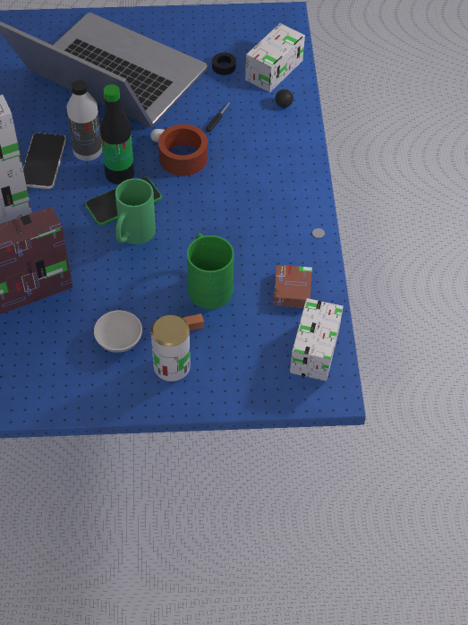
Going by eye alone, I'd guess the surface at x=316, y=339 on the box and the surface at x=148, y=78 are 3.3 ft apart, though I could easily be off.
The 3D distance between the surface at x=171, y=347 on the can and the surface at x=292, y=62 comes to 2.8 ft.
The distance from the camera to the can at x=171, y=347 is 6.1 ft.
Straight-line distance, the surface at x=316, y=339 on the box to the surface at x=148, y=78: 2.6 ft.
